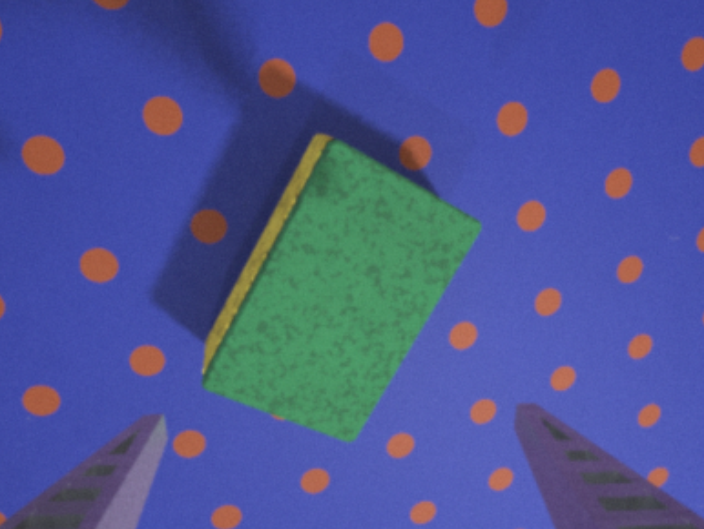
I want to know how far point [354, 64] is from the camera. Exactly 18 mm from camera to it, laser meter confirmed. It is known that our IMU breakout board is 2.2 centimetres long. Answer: It looks closer to 18 centimetres, so I'd double-check that 18 mm.
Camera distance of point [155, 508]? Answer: Its depth is about 21 centimetres.
